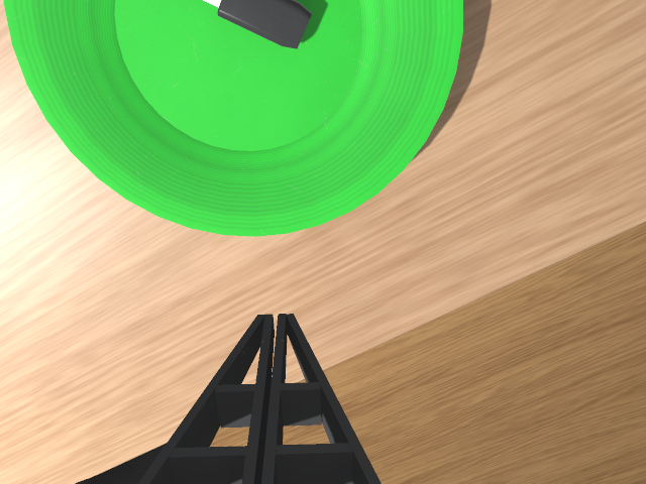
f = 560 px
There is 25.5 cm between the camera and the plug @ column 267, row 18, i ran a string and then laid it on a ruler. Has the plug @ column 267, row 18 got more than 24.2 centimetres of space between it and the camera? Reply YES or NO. YES
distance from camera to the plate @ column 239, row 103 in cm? 28.5
